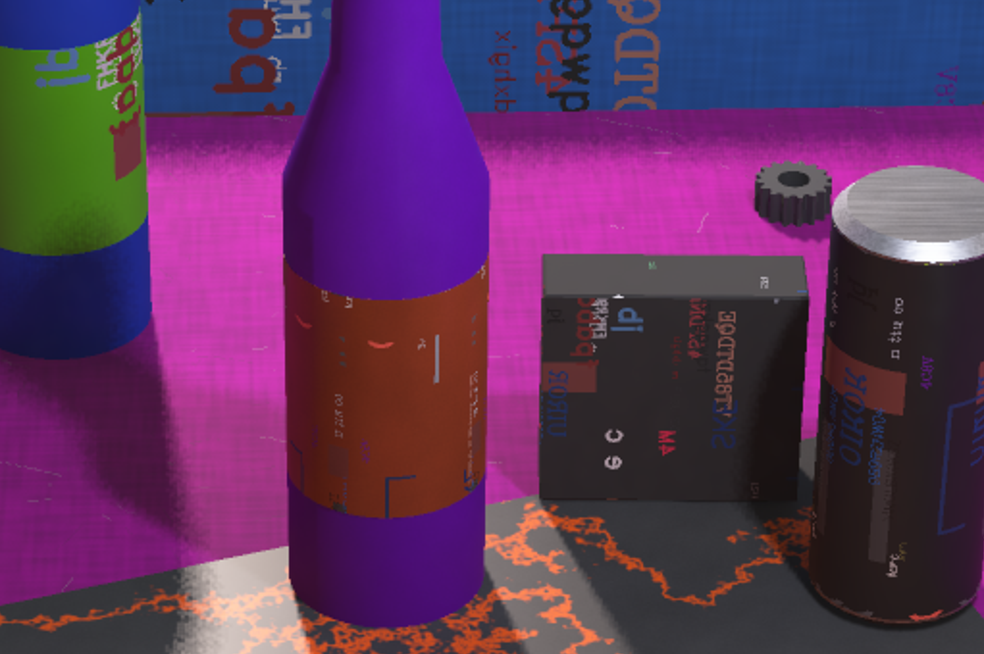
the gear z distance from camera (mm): 1466
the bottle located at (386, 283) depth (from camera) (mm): 1192
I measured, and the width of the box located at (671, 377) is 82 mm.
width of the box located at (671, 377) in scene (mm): 82
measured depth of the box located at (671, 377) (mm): 1300
